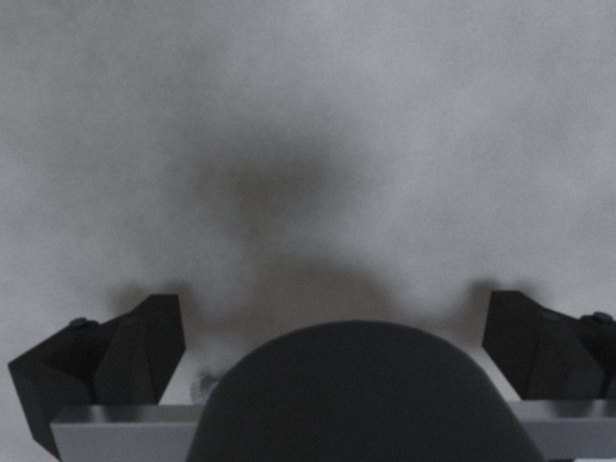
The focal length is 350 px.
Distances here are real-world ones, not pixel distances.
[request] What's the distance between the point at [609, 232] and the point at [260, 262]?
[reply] About 0.13 m.
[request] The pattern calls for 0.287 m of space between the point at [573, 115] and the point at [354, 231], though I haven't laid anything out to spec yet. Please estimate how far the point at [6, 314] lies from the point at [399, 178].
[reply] Close to 0.162 m.
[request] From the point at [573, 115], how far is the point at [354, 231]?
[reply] Roughly 0.081 m in a straight line.
